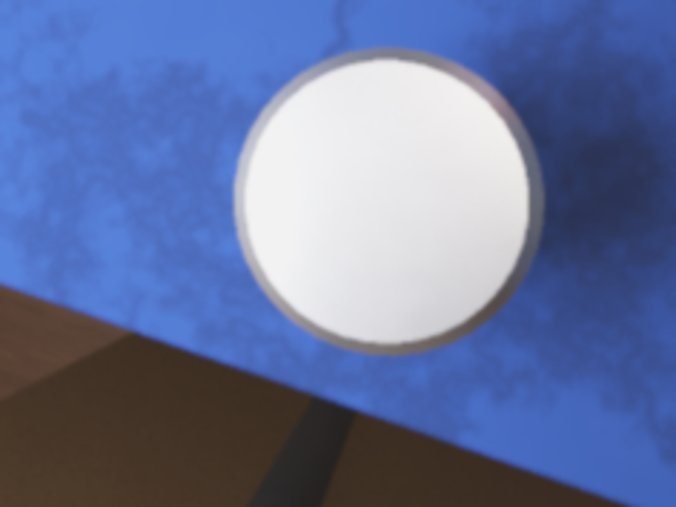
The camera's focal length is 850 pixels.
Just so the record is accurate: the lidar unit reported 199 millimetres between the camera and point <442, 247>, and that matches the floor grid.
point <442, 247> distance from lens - 199 millimetres
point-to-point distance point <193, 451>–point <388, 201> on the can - 702 millimetres
